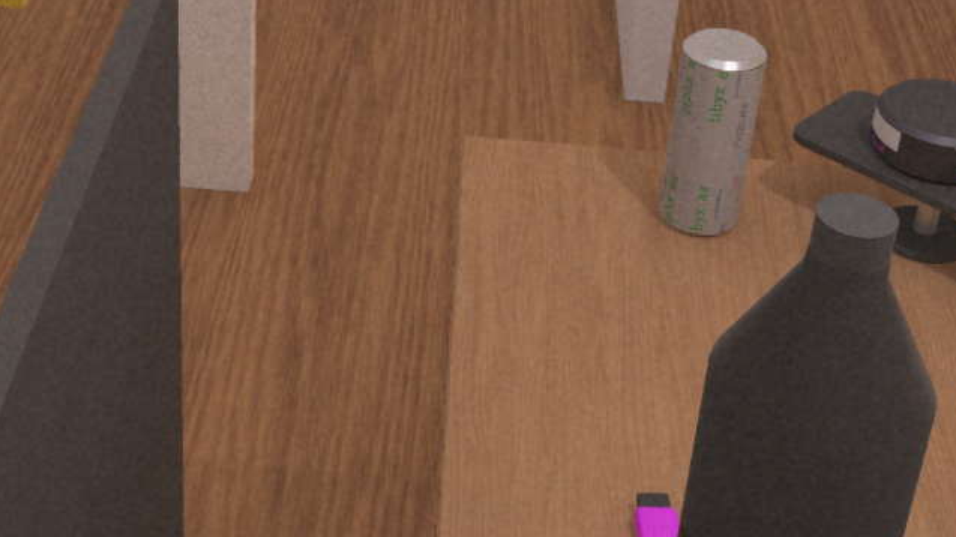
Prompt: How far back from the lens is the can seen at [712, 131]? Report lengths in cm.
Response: 115.5

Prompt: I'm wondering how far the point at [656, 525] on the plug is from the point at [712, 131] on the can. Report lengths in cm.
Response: 30

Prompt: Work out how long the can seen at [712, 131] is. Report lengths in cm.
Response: 13.9

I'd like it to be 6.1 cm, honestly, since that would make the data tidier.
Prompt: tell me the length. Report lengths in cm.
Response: 13.9

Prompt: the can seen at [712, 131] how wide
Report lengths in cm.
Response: 5.2

